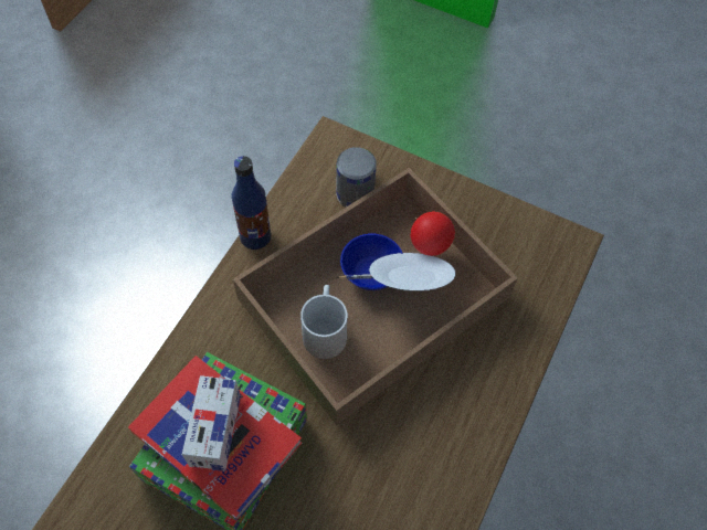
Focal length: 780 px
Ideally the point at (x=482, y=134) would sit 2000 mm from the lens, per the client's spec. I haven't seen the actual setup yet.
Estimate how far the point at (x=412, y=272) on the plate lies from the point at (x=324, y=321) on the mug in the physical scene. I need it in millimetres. 181 mm
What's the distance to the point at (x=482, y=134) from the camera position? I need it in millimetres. 2691 mm
